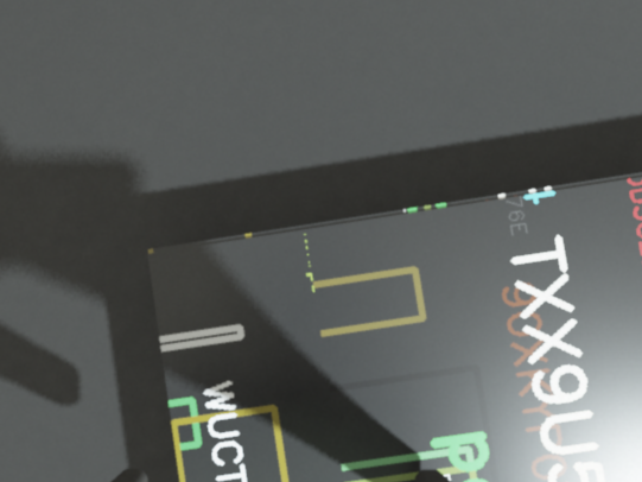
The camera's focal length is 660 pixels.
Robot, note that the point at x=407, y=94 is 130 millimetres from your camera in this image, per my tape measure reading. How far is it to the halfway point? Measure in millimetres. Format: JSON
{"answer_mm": 65}
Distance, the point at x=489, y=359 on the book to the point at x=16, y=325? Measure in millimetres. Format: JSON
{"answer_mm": 89}
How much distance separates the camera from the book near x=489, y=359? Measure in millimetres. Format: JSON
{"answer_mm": 105}
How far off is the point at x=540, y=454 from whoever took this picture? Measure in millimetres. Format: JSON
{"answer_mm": 105}
